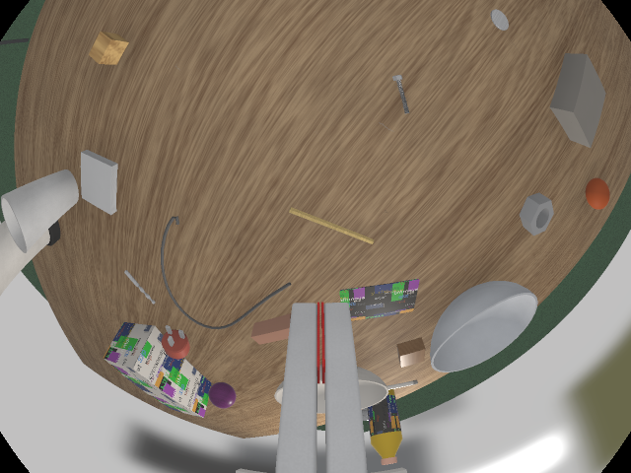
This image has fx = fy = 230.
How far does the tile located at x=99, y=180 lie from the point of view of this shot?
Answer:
15.5 centimetres.
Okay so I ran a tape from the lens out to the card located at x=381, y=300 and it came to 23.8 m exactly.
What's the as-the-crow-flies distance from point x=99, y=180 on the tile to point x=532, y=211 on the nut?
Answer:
44.1 centimetres.
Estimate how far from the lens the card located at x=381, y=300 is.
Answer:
That 23.8 m doesn't fit this picture. I'd estimate 23.8 centimetres.
